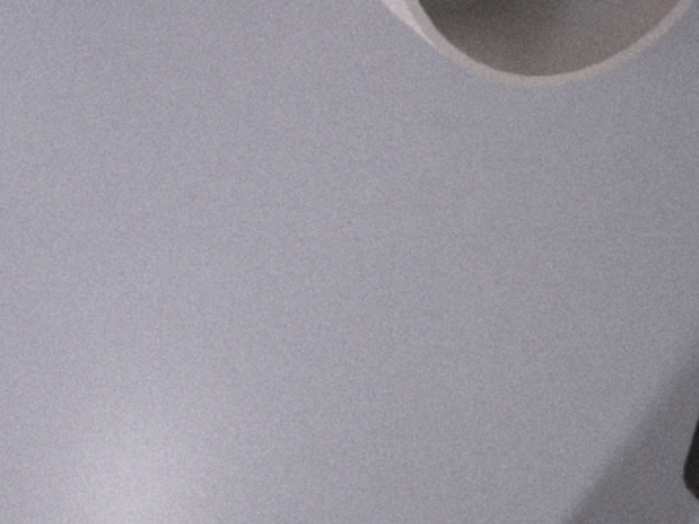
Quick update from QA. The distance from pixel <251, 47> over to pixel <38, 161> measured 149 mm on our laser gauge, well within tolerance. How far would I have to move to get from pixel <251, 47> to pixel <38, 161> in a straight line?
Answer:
149 mm.
